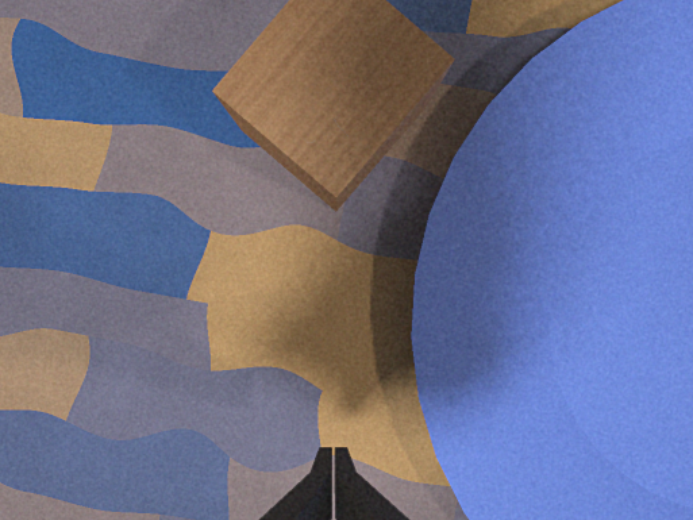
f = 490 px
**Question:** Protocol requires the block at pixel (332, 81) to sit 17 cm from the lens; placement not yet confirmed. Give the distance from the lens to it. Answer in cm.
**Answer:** About 14.2 cm.

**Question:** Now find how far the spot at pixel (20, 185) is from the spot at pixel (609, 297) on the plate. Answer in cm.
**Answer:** Roughly 22.8 cm in a straight line.

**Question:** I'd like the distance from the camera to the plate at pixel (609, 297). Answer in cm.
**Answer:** Around 18.6 cm.

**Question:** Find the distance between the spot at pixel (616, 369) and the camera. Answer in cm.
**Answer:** The depth is 18.7 cm.

